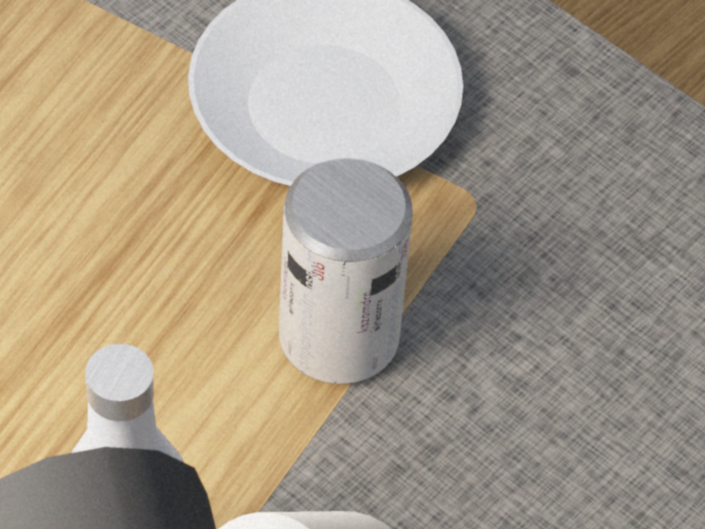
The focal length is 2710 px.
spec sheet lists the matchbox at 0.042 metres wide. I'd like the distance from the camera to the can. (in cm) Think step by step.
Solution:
True size ≈ 6.4 cm
Edge pixels: (281, 267), (405, 274)
Size in the image = √((405 − 281)² + (274 − 267)²) = 124 px
Distance = focal length × true size ÷ size in the image = 2710 × 6.4 ÷ 124 = 139.9 cm
